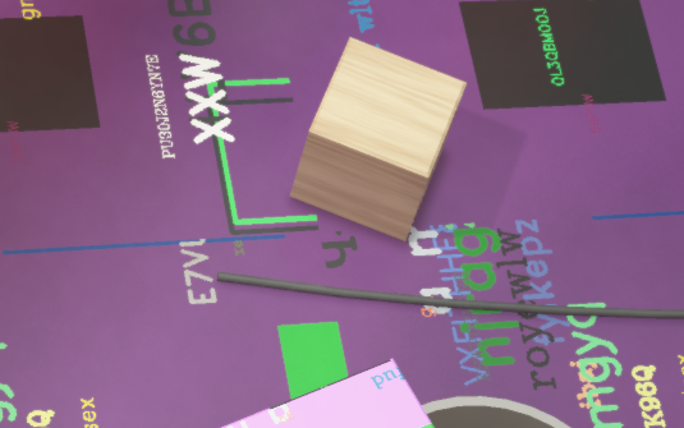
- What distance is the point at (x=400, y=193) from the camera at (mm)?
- 993 mm
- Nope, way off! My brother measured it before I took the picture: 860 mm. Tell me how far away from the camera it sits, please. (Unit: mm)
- 860 mm
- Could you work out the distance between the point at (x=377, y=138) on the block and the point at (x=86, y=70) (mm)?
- 95 mm
